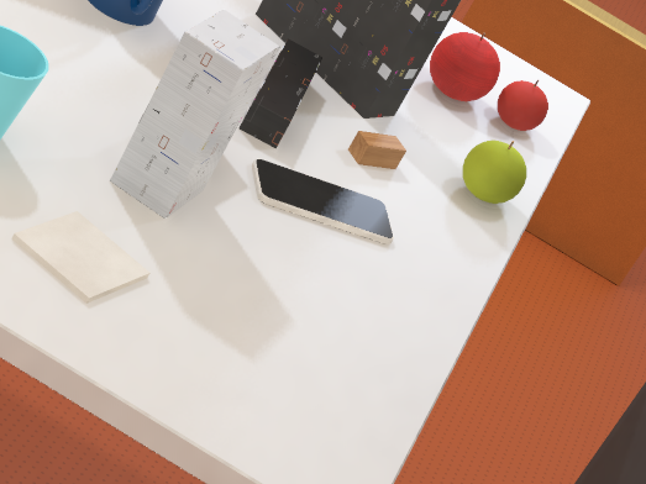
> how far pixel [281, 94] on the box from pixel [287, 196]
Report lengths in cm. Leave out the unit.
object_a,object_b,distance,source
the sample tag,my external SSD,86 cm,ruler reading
16
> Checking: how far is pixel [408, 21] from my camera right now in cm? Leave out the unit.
239
